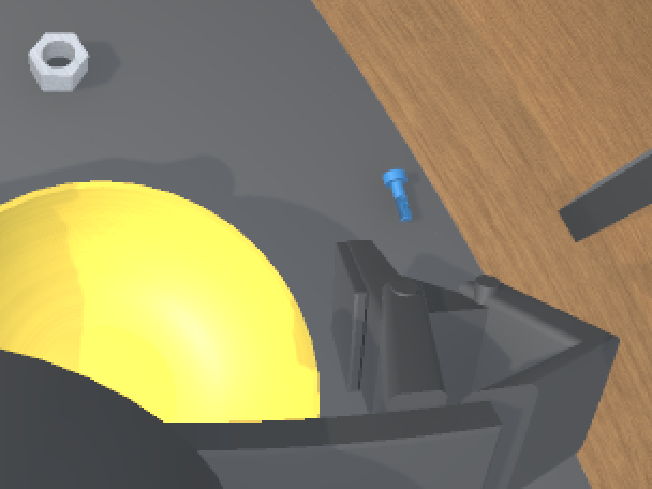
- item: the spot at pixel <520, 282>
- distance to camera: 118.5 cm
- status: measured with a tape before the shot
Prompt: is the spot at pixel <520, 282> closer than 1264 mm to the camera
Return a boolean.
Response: True

